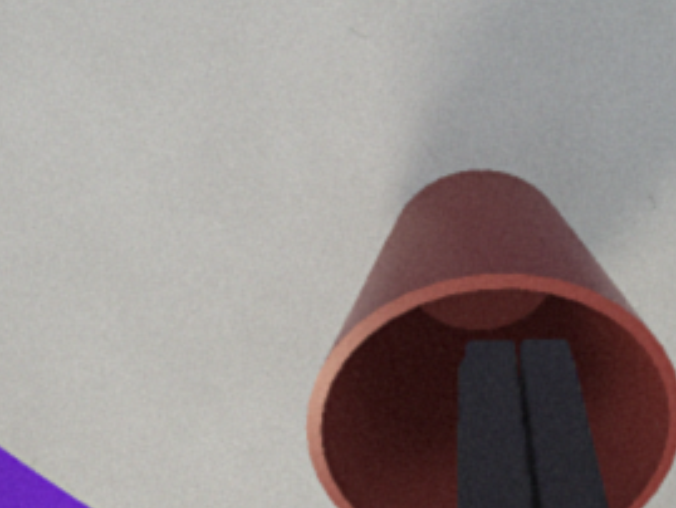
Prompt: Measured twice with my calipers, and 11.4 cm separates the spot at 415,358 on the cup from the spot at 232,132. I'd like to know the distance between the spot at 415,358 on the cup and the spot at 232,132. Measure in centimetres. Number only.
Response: 11.4

